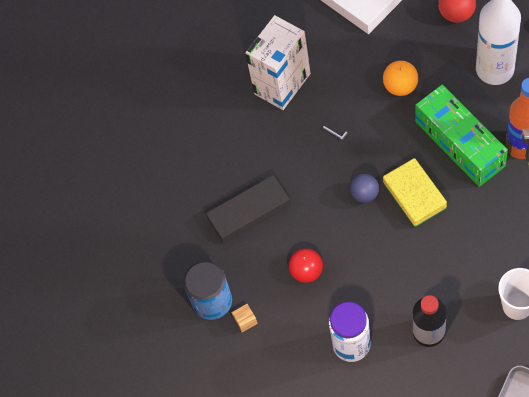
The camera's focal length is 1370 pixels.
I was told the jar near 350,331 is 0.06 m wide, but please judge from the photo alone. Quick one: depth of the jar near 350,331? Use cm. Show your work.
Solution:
Real span ≈ 6.6 cm
Edge pixels: (330, 334), (368, 328)
Span in pixels = √((368 − 330)² + (334 − 328)²) = 38 px
Depth = focal length × real span ÷ span in pixels = 1370 × 6.6 ÷ 38 = 237.9 cm
